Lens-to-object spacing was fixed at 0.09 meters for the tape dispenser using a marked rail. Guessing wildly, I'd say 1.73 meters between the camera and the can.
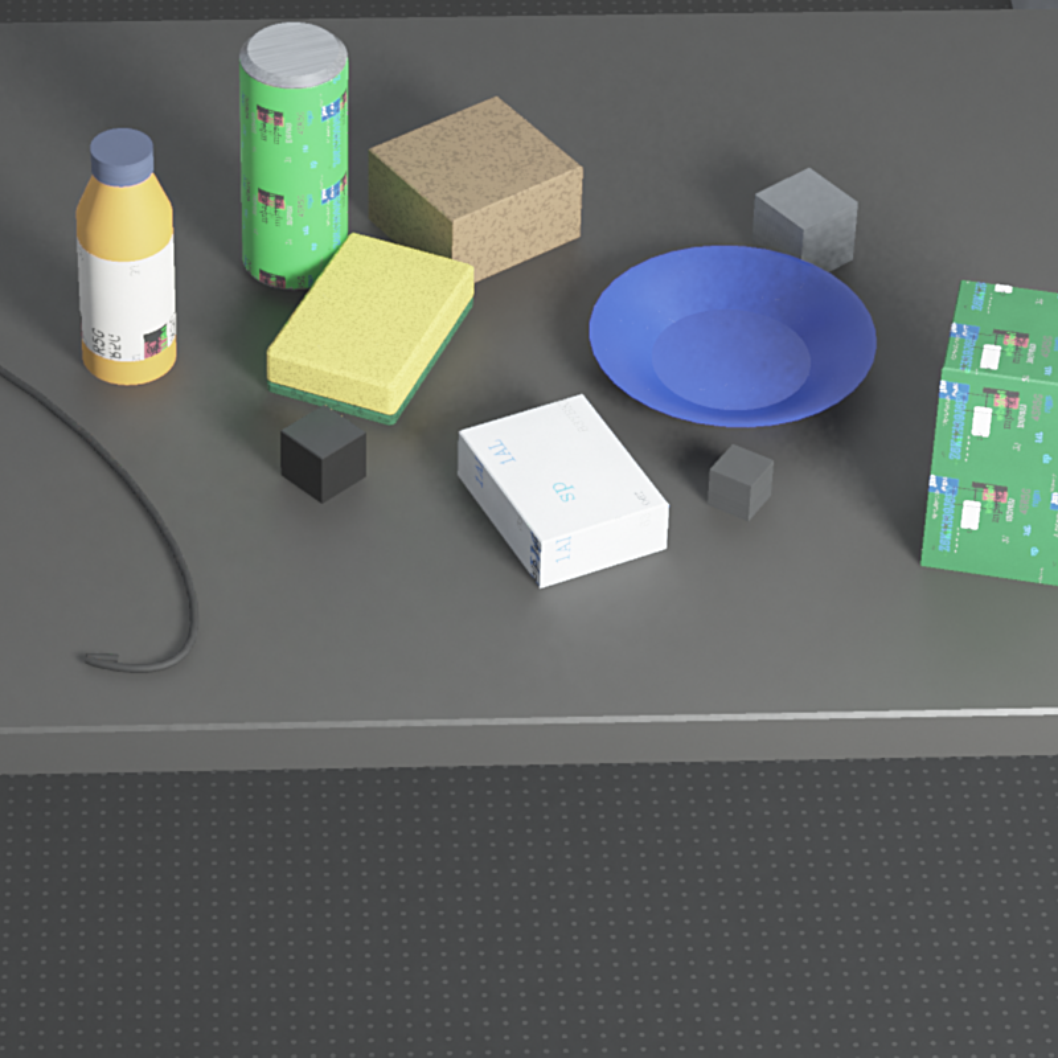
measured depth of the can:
2.34 meters
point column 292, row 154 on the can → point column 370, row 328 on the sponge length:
0.09 meters
